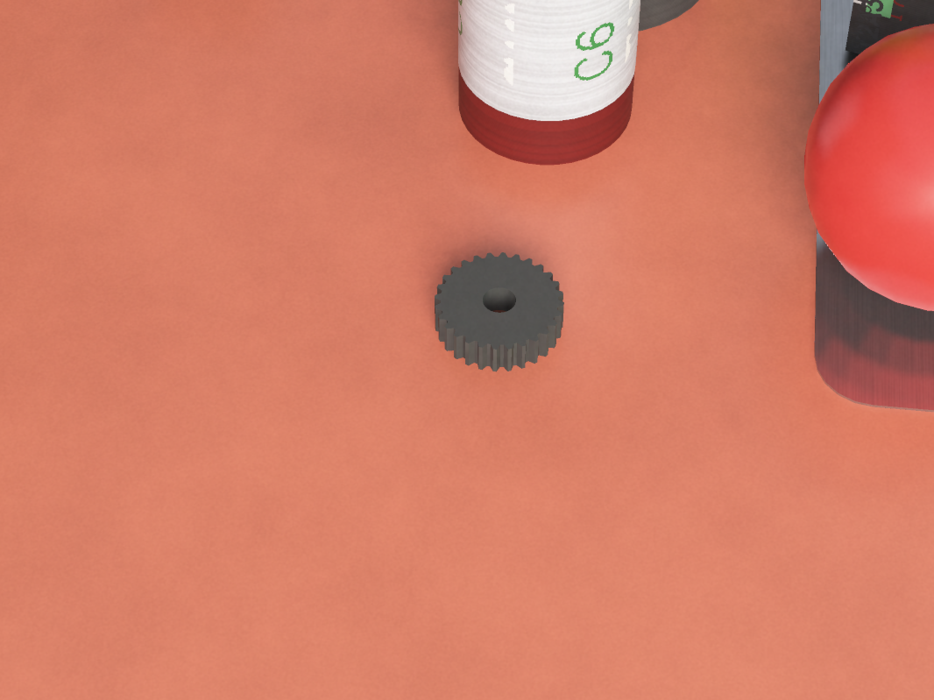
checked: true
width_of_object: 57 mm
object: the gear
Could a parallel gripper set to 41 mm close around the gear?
No
